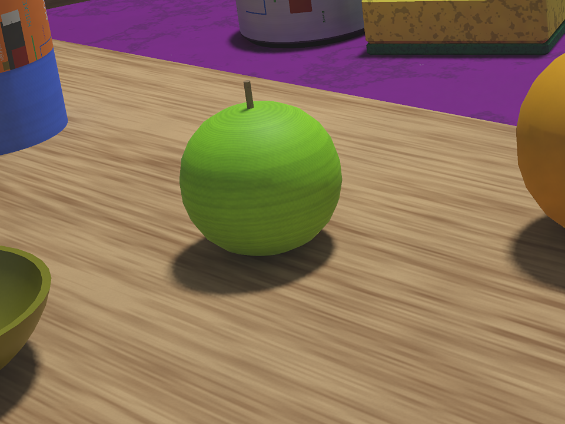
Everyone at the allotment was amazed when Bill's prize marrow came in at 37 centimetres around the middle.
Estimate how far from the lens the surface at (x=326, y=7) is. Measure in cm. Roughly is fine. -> 74
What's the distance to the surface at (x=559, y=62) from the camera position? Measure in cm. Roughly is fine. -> 46
